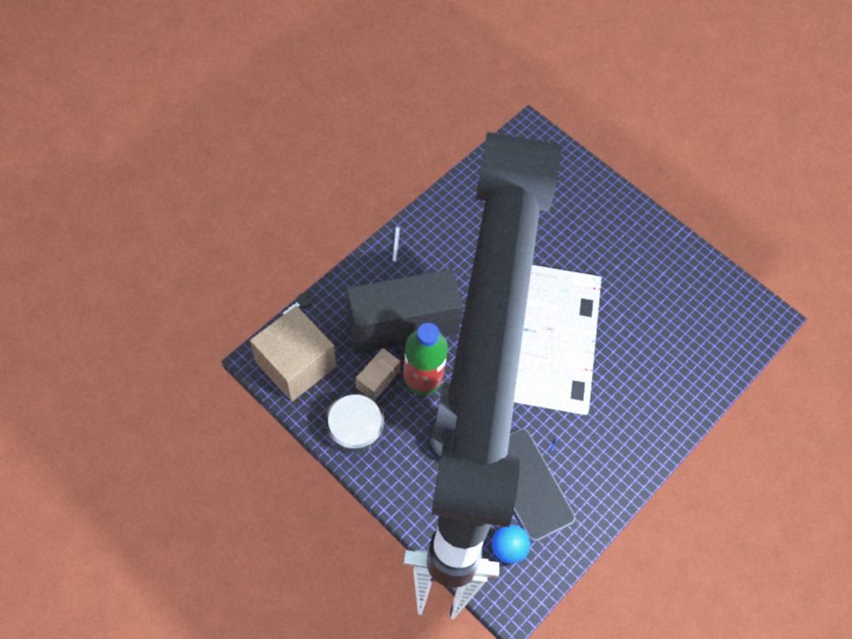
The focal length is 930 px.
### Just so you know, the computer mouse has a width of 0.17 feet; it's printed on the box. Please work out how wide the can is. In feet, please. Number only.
0.3

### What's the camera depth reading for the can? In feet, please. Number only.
4.5

